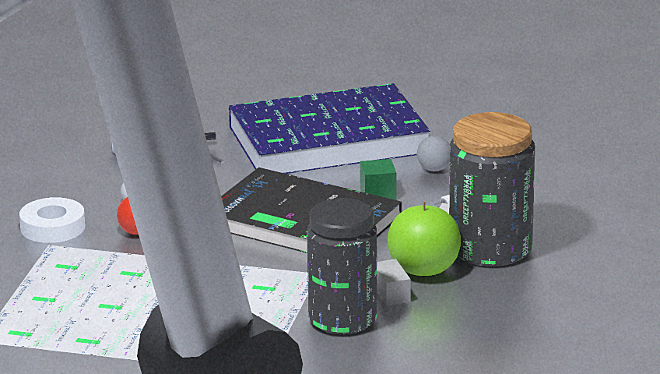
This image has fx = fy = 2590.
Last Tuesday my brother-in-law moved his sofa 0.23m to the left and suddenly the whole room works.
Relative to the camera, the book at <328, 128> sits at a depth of 2.95m.
